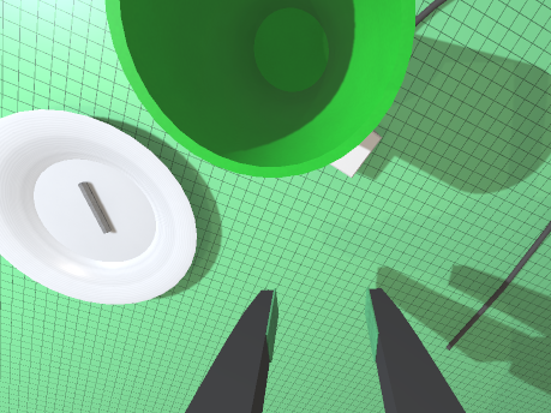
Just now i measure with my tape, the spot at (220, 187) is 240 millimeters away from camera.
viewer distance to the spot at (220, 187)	240 millimeters
